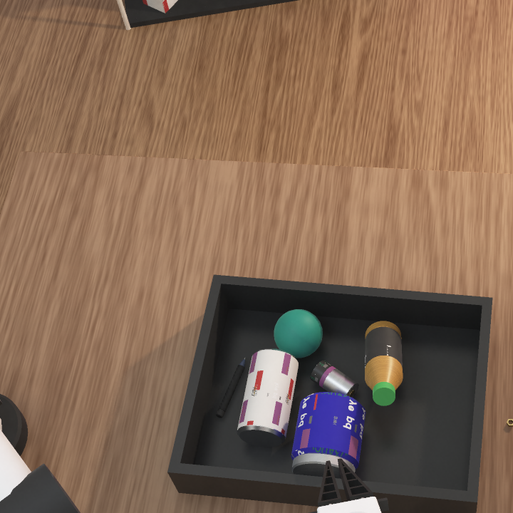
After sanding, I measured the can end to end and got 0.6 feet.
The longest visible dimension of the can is 0.6 feet.
